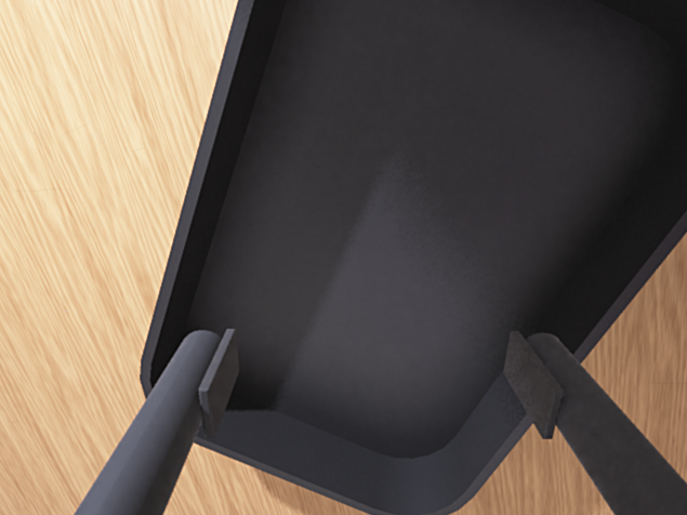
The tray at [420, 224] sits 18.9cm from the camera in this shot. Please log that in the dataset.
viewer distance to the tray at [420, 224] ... 18.9cm
